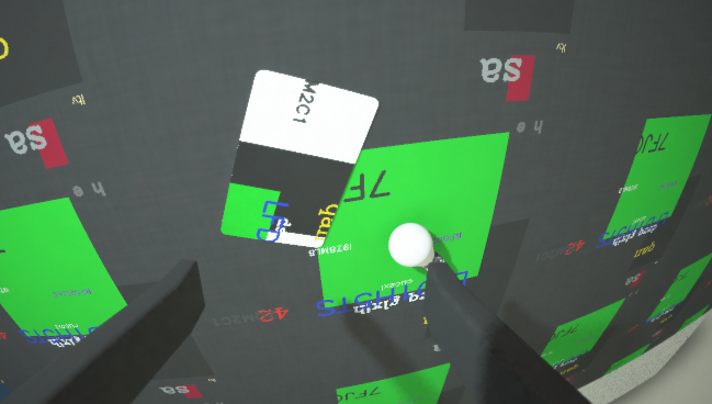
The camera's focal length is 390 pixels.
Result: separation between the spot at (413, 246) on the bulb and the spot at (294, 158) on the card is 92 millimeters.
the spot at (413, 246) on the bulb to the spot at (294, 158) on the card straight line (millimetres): 92
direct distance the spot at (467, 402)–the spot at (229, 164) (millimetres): 500
